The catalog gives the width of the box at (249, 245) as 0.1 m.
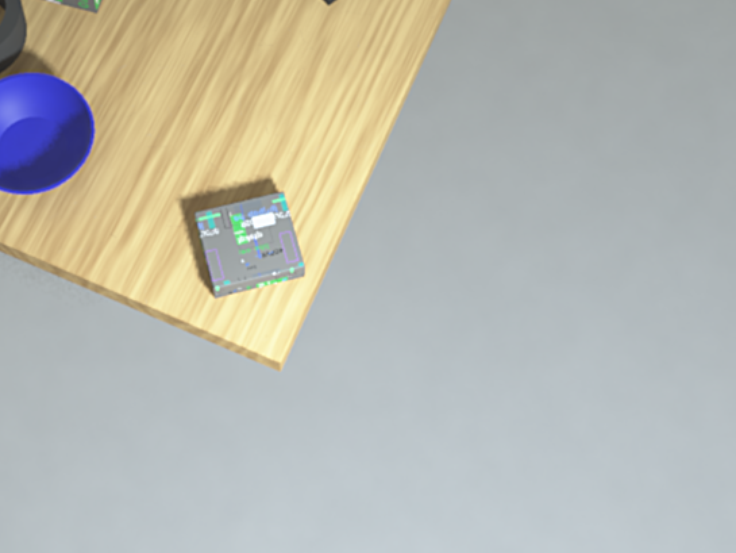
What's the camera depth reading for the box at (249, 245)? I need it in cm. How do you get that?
Physical span = 10.0 cm (given)
Opposite edges: (205, 255), (295, 233)
Span in pixels = √((295 - 205)² + (255 - 233)²) = 93 px
Focal length ≈ 1780 px
Depth = focal length × physical span / span in pixels = 1780 × 10.0 / 93 = 191.4 cm
